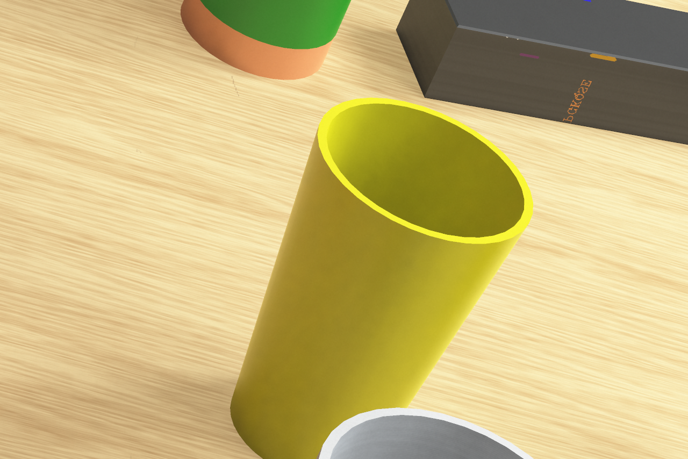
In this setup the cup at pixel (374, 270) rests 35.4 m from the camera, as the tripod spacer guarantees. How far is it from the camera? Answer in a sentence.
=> 35.4 m can't be right. It looks like about 35.4 in.
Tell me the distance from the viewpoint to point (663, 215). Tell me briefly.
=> Estimated at 46.2 in.
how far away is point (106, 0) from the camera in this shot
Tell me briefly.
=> Around 45.1 in.
